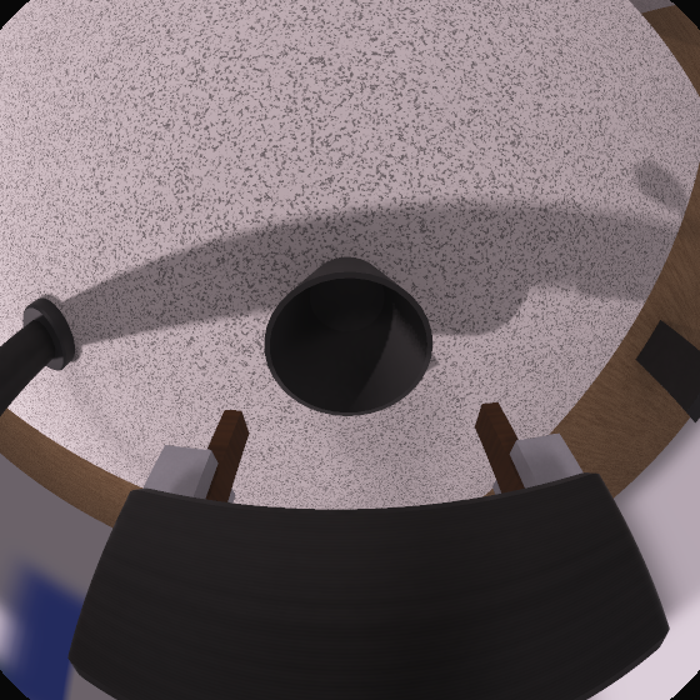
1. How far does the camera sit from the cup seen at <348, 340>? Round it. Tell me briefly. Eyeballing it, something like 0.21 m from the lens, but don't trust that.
The distance from the camera to the cup seen at <348, 340> is 0.22 m.
